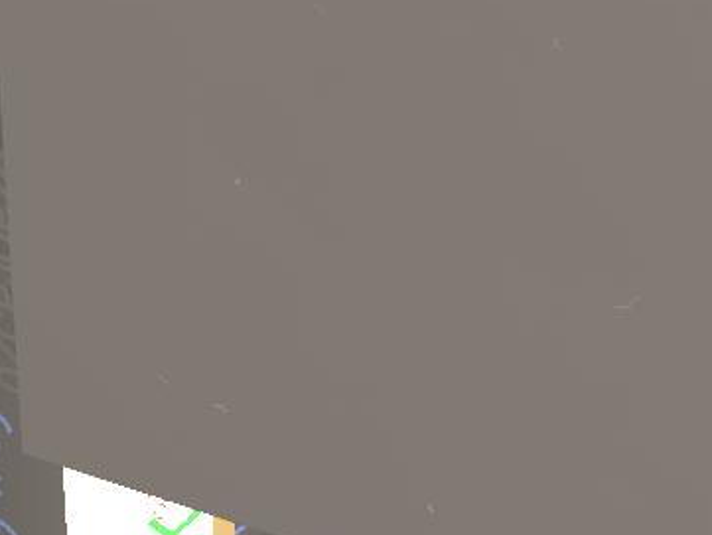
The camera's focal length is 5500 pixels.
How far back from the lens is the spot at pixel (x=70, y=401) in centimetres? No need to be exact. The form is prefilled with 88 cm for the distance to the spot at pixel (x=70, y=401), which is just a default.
Roughly 104 cm

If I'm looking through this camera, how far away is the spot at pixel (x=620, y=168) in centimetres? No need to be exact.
Roughly 94 cm

